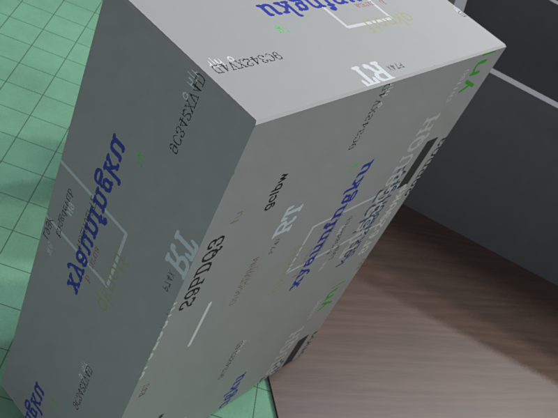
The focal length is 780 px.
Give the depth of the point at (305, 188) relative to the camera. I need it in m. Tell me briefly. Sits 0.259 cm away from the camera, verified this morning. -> Roughly 0.259 meters. The 0.259 cm figure must have the wrong number or unit.
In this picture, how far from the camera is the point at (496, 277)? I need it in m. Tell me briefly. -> Somewhere near 0.552 meters.
